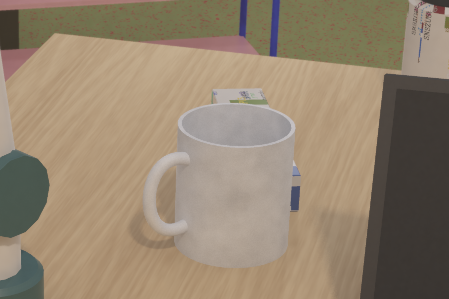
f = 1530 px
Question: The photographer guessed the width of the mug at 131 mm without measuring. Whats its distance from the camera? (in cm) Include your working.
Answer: Actual size ≈ 11.2 cm
Endpoints: (146, 179), (291, 189)
Size in pixels = √((291 − 146)² + (189 − 179)²) = 145 px
Distance from the camera = focal length × actual size / size in pixels = 1530 × 11.2 / 145 = 118.2 cm
